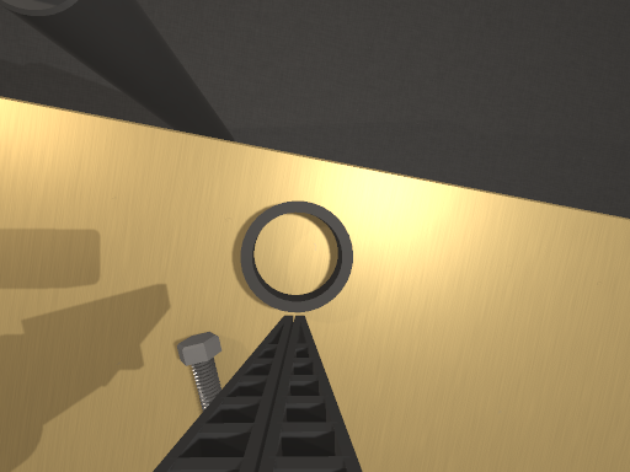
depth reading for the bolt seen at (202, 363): 305 mm
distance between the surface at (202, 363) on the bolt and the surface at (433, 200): 250 mm
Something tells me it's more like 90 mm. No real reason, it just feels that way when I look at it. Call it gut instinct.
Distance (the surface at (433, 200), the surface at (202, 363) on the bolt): 250 mm
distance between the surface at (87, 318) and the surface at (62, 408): 85 mm
